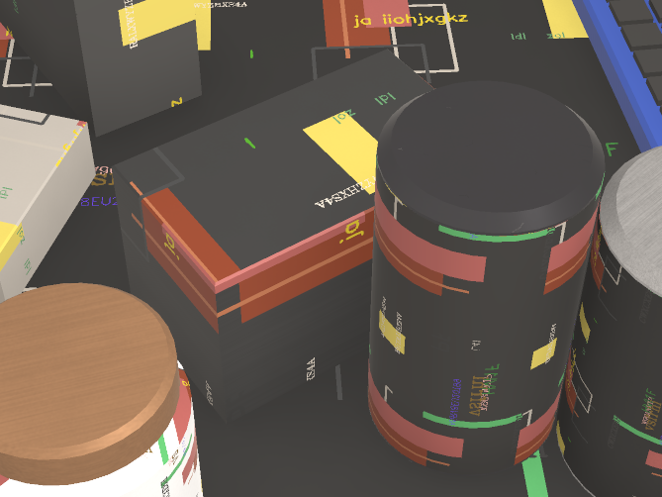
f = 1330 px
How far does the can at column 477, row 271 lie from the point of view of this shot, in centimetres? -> 37.6 cm
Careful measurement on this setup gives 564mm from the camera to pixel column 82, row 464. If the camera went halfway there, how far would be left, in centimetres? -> 28.2 cm
